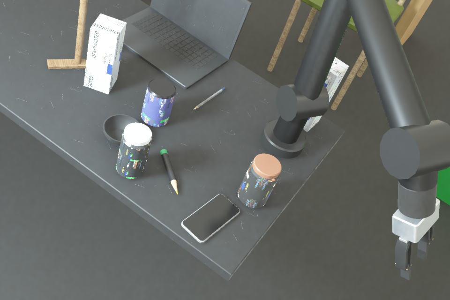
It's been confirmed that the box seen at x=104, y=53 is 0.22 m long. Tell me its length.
0.22 m

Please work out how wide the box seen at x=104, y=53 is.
0.09 m

